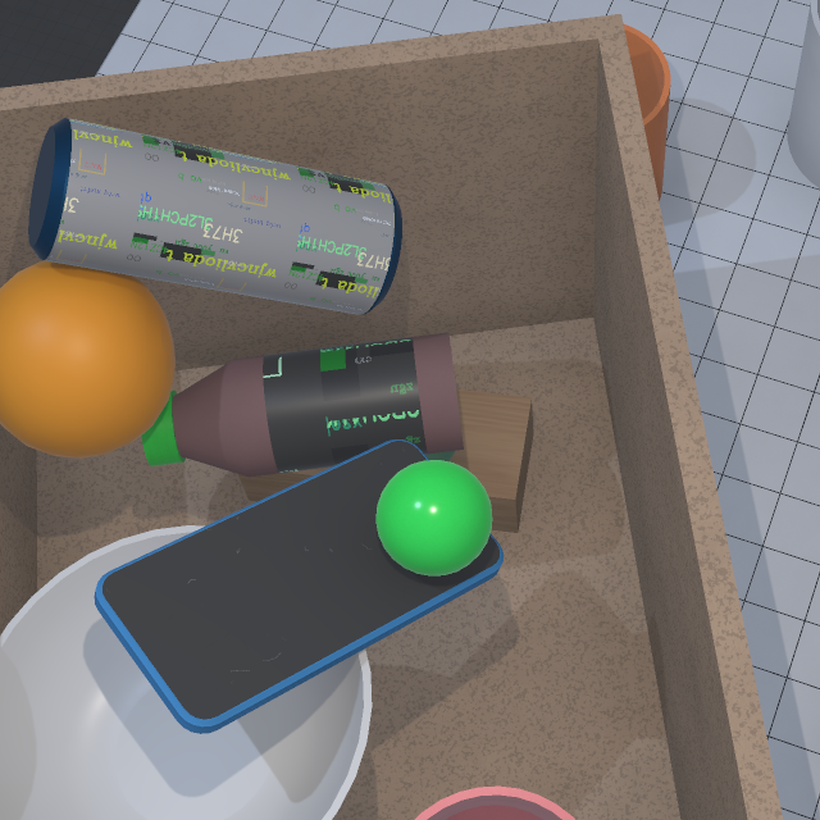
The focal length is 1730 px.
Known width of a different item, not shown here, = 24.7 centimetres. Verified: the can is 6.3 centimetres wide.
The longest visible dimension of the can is 16.6 centimetres.
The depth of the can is 77.1 centimetres.
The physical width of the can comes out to 6.3 centimetres.
